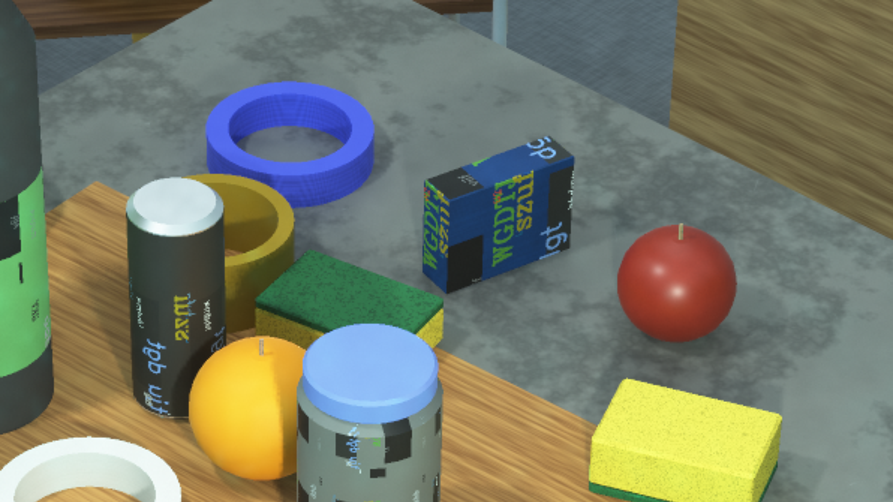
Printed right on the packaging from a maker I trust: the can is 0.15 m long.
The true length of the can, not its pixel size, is 0.15 m.
